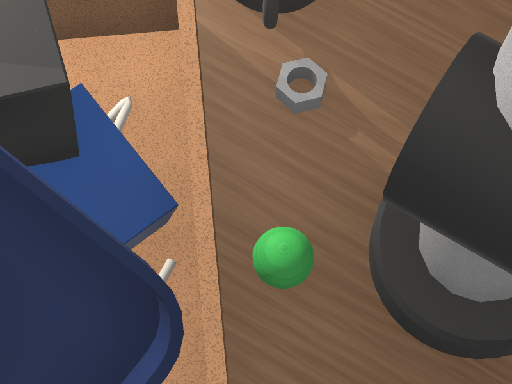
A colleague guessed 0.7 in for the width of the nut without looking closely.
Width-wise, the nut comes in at 1.3 in.
